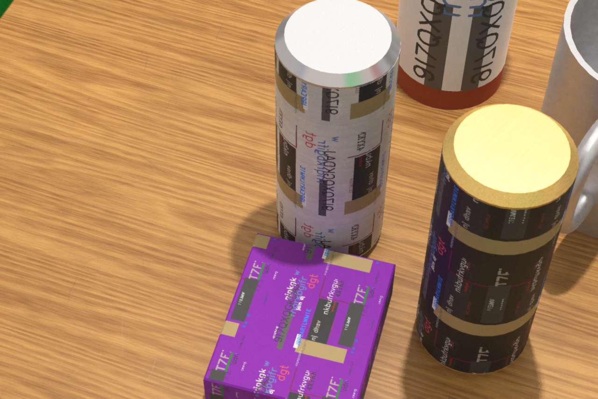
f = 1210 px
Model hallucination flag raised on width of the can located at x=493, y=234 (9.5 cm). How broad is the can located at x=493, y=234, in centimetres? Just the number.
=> 5.2
